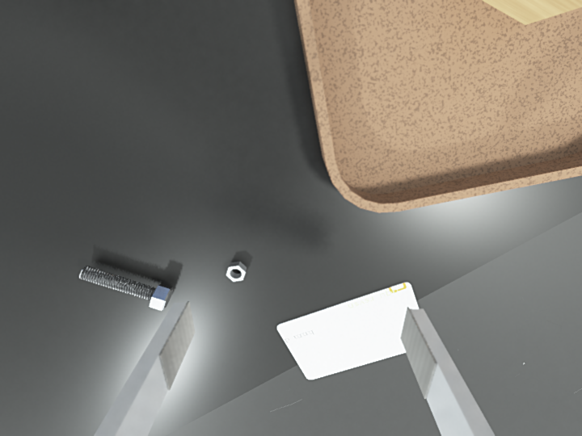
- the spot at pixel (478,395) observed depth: 202 mm
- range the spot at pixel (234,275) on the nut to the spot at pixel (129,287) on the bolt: 59 mm
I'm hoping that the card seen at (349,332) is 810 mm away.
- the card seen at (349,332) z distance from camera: 180 mm
